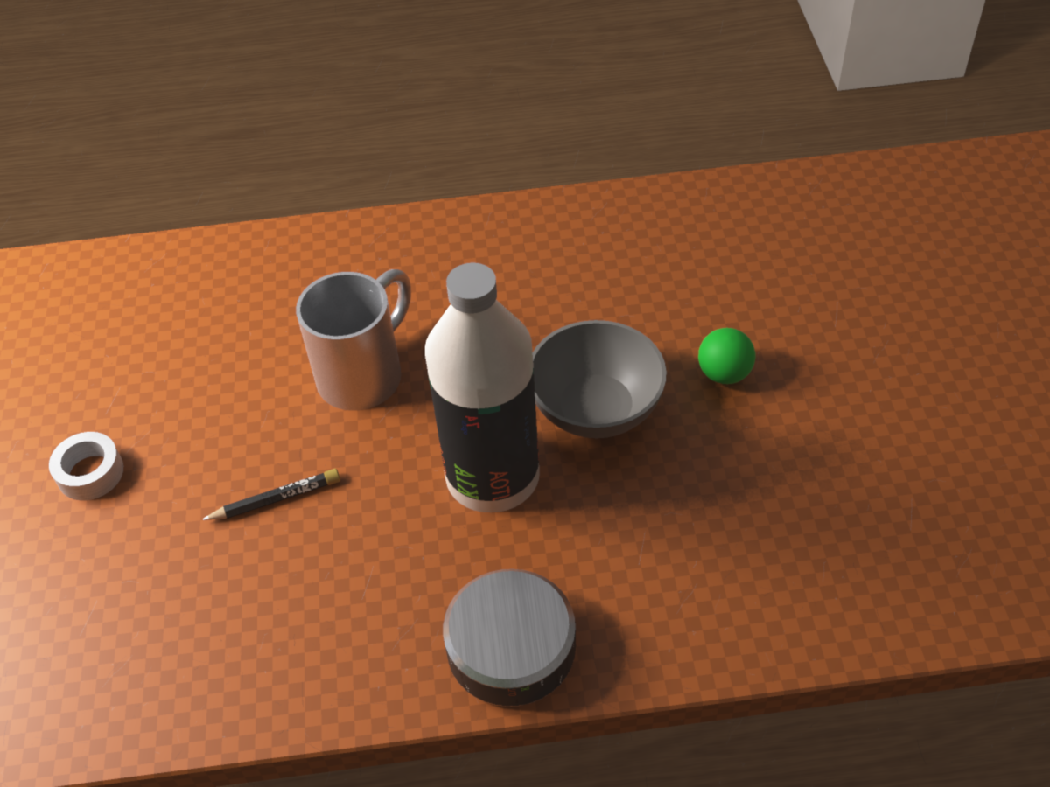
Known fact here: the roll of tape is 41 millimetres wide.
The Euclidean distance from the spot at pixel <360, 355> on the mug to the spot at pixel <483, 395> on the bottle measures 135 millimetres.
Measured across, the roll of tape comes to 41 millimetres.
